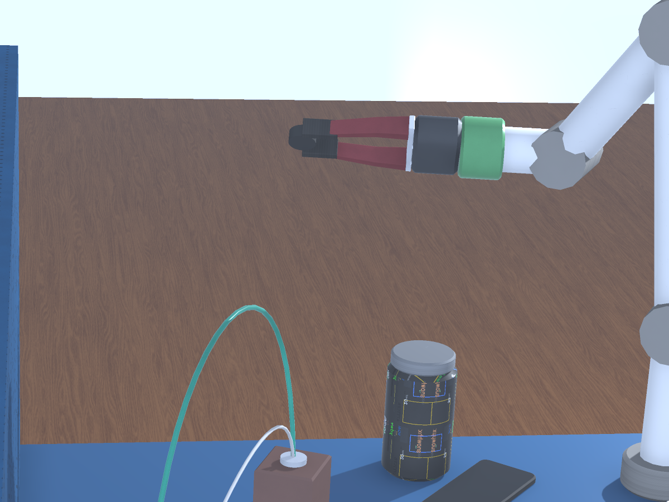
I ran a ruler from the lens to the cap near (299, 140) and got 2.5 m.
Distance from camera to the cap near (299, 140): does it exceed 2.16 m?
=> yes
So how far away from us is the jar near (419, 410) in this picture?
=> 2.38 m
